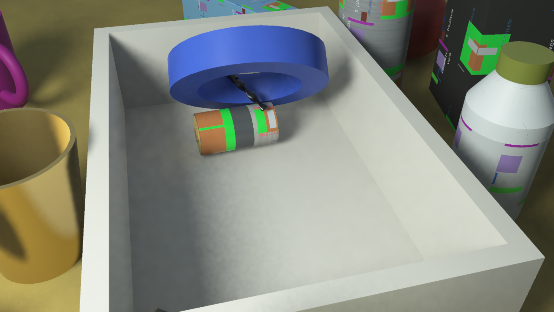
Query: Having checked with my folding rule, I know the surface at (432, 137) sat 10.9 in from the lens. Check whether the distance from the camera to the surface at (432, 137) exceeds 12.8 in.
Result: no
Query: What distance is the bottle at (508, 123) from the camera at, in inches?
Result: 10.9 in
